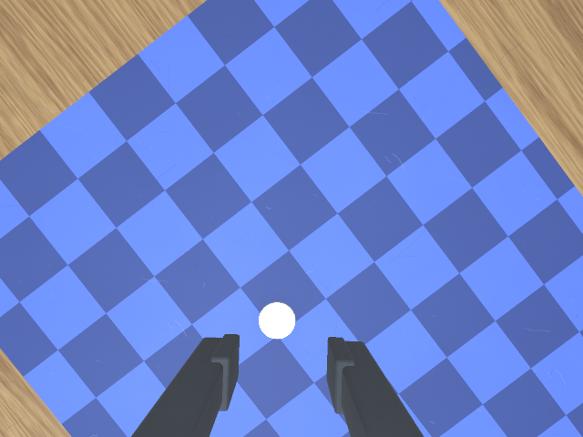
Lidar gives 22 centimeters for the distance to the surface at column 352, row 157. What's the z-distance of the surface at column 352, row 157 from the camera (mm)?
From what you told me, 220 millimeters.
